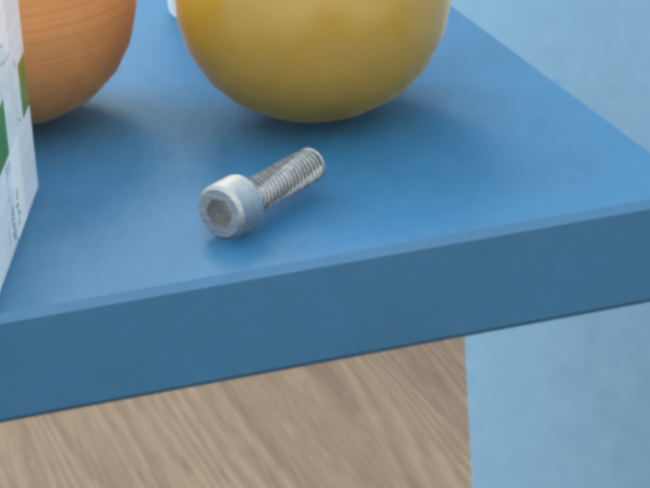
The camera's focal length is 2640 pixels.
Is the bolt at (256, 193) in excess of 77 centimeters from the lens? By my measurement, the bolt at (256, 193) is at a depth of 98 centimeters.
yes
